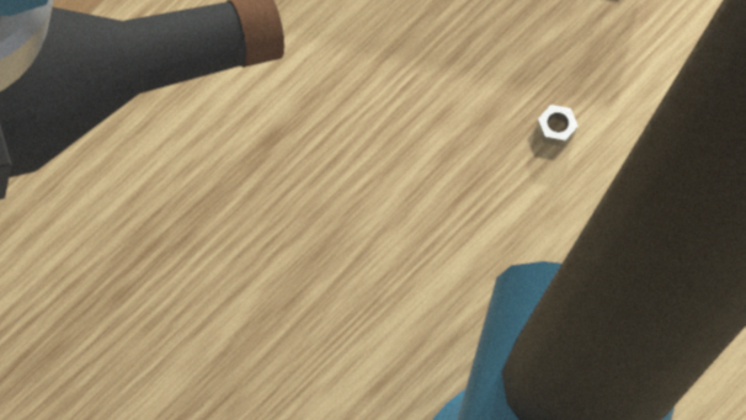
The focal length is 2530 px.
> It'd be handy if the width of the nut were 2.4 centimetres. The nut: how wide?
2.1 centimetres.
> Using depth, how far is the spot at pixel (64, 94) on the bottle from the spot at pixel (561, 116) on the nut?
45.5 centimetres.
